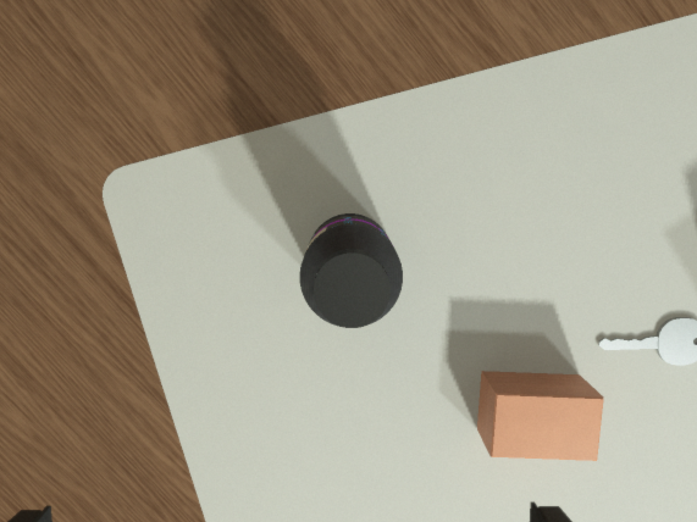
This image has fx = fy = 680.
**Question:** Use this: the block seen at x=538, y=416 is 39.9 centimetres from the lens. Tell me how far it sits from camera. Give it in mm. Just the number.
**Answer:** 399

